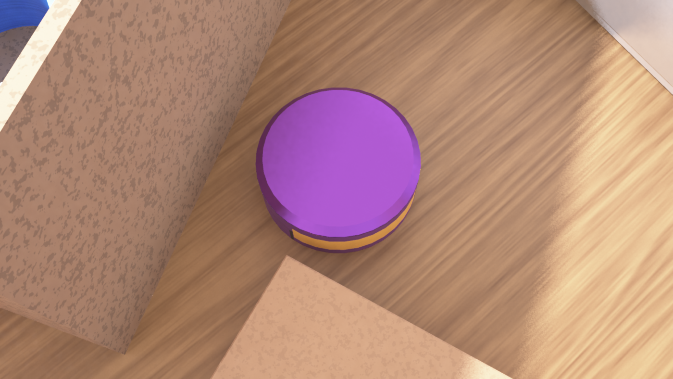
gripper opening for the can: 8.3 cm
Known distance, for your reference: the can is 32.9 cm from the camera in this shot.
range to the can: 32.9 cm
